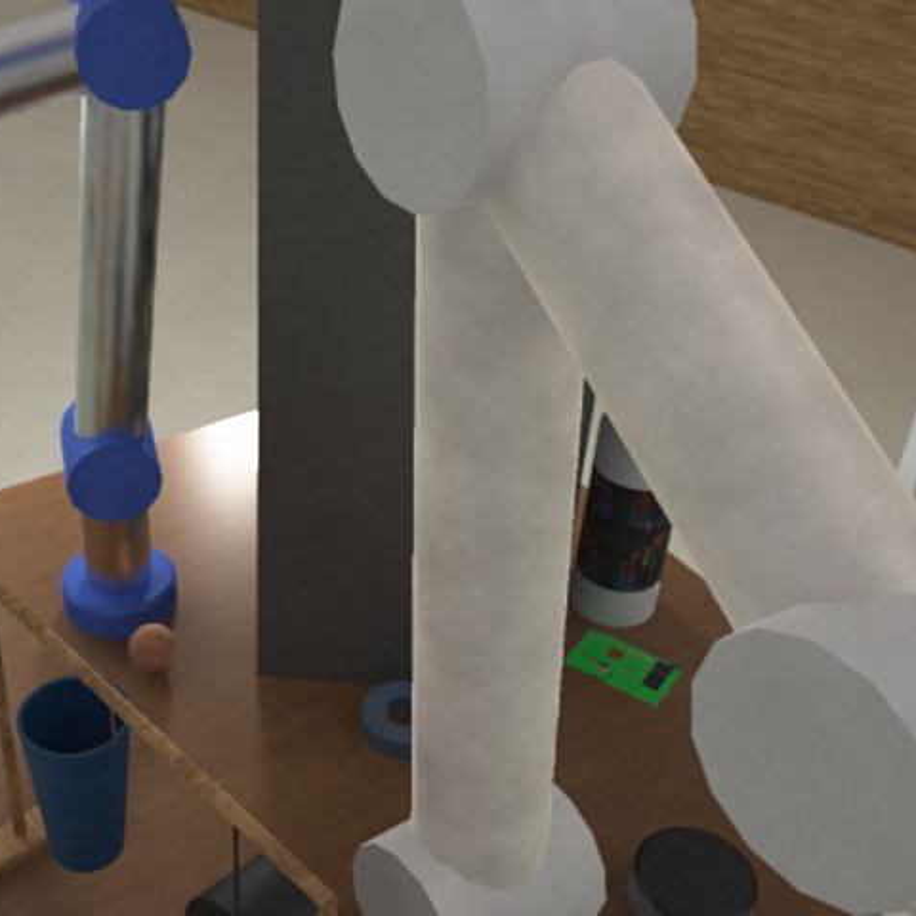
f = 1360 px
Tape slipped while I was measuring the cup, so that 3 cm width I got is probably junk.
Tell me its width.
5.7 cm

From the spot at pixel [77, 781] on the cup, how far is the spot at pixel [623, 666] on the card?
54.4 cm

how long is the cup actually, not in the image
12.2 cm

